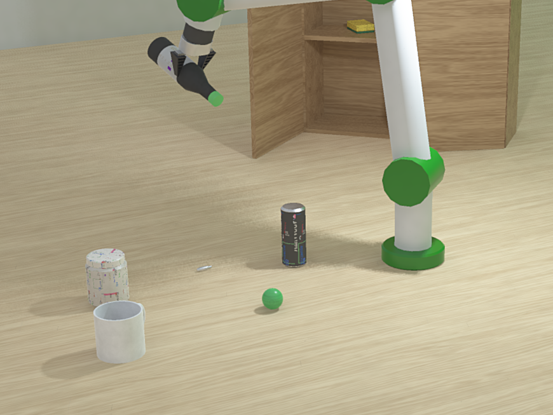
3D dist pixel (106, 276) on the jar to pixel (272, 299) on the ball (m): 0.33
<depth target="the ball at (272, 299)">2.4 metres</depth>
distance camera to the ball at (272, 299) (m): 2.4
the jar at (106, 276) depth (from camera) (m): 2.42
